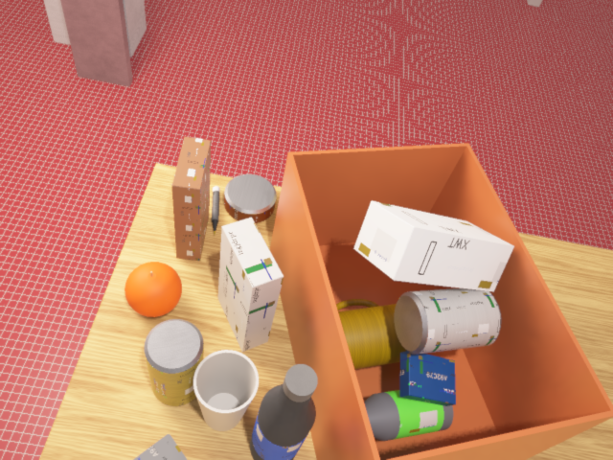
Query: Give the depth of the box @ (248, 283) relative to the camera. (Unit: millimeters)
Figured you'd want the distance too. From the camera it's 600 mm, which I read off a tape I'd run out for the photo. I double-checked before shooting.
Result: 600
